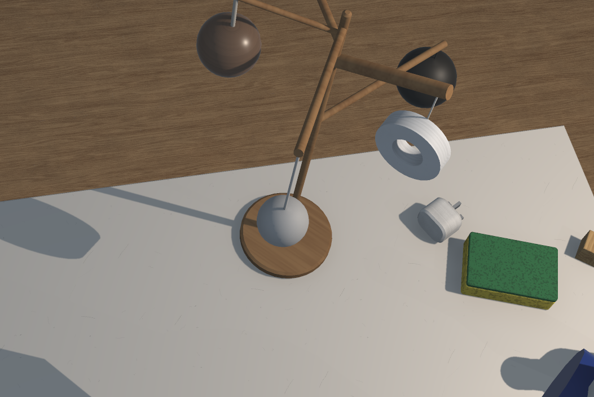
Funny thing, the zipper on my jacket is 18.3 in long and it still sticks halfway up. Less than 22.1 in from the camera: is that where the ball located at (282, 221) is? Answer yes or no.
no
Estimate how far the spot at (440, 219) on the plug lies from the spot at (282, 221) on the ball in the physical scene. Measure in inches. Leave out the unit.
17.4
